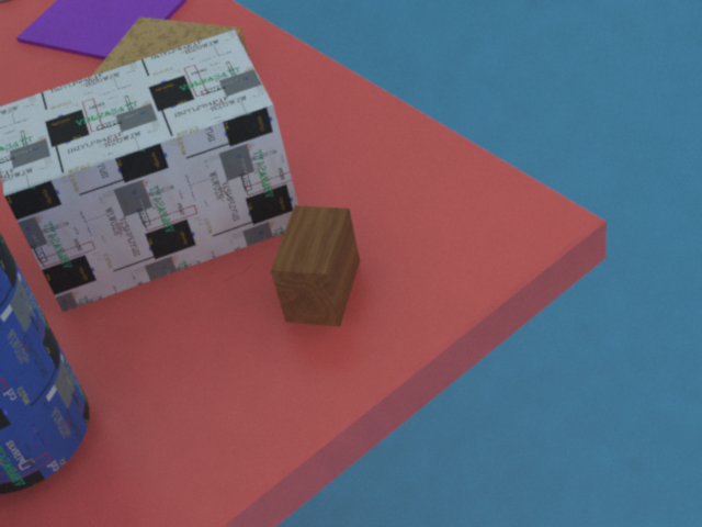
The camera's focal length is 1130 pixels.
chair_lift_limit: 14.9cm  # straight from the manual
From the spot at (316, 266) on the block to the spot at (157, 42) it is 23.7cm.
